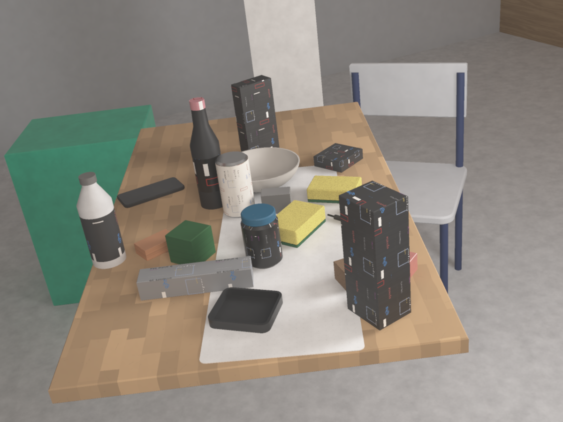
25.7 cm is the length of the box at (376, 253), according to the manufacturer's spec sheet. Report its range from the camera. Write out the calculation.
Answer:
Actual span = 25.7 cm (from the question)
Edges: (372, 180), (383, 328)
Apparent span = √((383 − 372)² + (328 − 180)²) = 148 px
Focal length ≈ 680 px
Distance from the camera = focal length × actual span / apparent span = 680 × 25.7 / 148 = 118.1 cm
